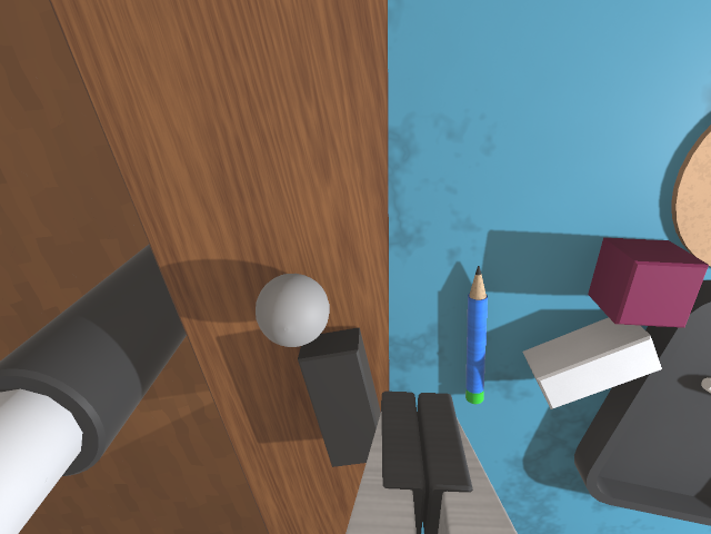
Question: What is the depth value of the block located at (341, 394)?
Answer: ~26.1 centimetres

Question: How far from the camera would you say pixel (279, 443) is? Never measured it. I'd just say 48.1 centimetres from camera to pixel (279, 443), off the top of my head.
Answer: ~31.3 centimetres

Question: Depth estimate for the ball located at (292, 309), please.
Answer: ~22.7 centimetres

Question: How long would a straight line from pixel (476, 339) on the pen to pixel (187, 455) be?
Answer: ~136.2 centimetres

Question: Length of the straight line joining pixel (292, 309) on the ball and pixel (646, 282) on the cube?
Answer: ~17.1 centimetres

